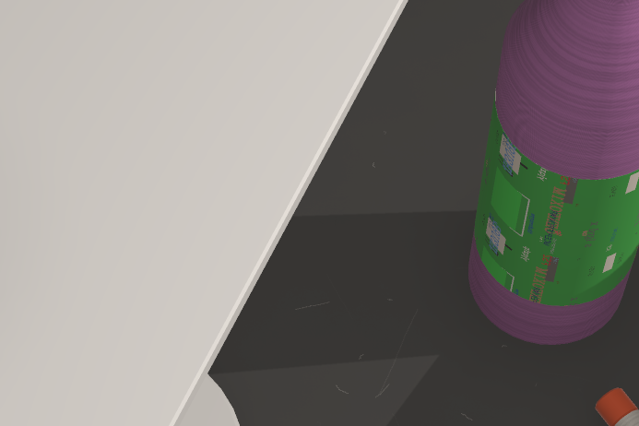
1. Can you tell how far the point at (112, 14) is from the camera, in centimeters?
61.2 centimetres
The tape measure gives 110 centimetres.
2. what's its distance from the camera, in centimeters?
110 centimetres
